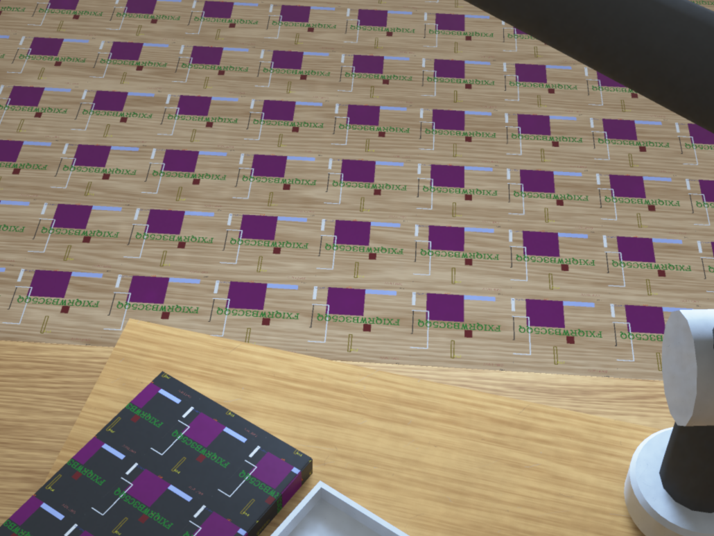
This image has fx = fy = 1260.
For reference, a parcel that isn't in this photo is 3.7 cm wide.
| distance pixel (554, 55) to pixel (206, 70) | 81 cm |
